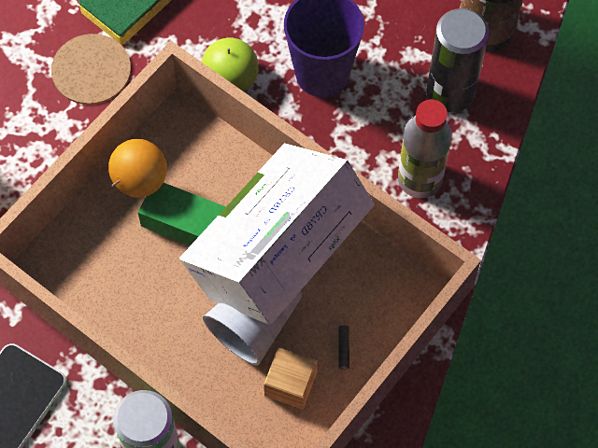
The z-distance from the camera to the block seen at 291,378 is 147cm.
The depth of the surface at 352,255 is 156cm.
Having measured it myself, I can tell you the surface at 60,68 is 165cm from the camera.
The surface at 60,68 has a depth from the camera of 165cm.
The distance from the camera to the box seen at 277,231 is 142cm.
